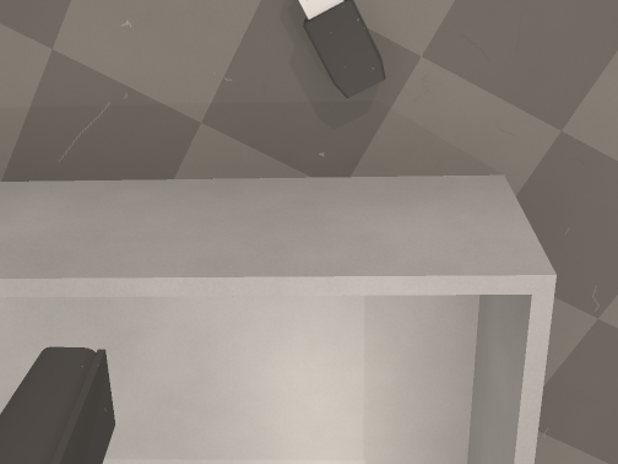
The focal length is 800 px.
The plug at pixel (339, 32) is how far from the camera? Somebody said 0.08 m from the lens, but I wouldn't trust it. about 0.237 m
